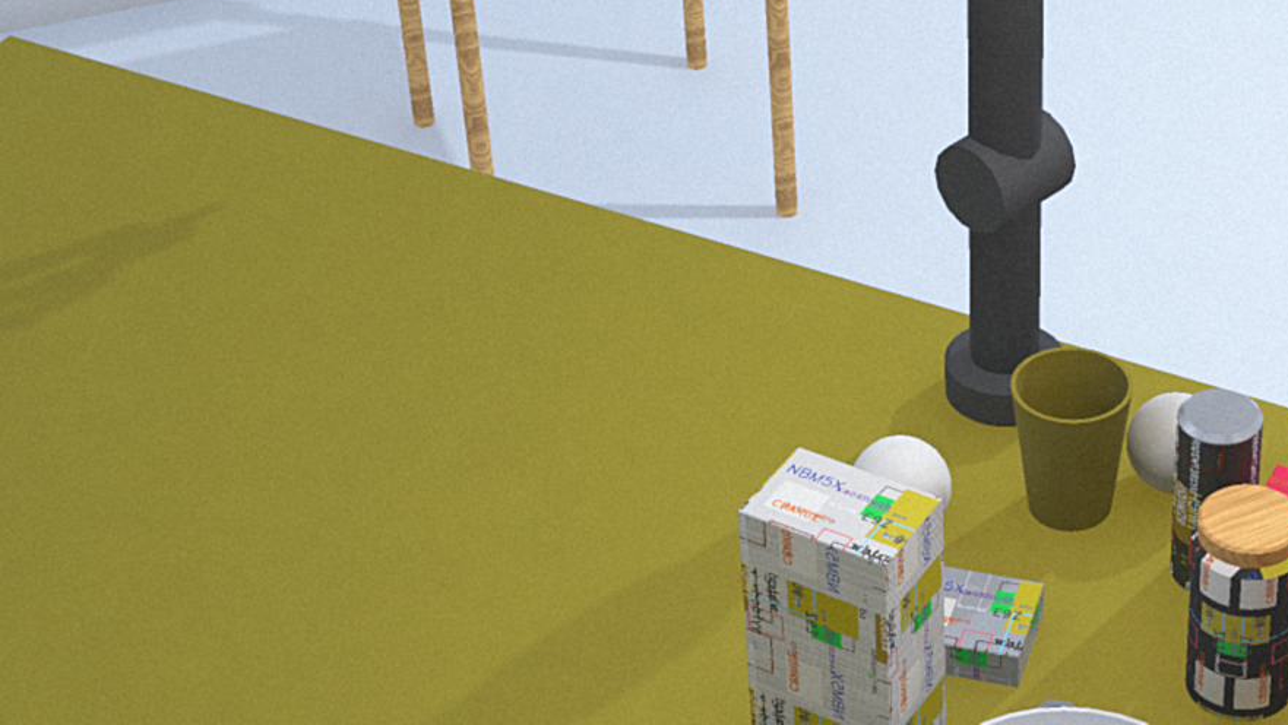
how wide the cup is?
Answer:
7cm
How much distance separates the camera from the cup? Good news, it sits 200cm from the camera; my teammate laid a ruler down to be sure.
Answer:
200cm
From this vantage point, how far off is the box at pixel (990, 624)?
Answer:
195cm
